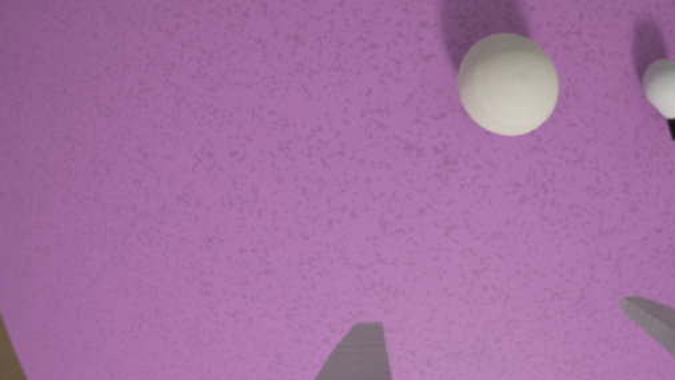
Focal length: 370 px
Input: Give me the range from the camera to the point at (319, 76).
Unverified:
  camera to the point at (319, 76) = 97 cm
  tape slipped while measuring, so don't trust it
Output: Depth: 22.9 cm.
